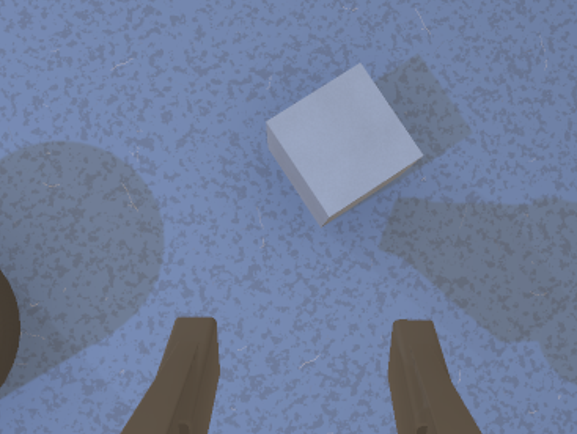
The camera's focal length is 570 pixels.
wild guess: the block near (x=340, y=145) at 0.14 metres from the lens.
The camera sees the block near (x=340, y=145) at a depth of 0.206 metres.
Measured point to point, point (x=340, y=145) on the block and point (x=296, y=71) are 0.062 metres apart.
